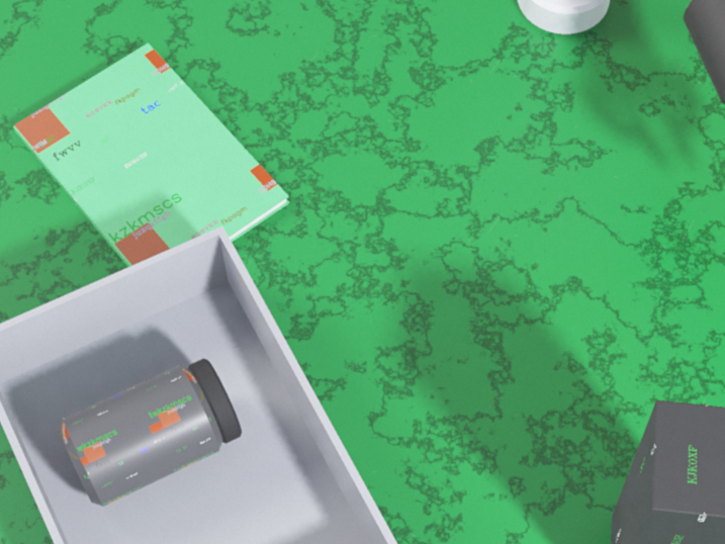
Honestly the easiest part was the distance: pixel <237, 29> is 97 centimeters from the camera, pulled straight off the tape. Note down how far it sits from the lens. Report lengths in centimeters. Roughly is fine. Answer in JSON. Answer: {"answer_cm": 97}
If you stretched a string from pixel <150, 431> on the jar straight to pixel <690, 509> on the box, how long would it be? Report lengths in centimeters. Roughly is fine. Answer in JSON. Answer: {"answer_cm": 28}
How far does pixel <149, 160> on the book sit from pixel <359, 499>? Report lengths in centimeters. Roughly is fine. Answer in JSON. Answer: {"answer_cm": 26}
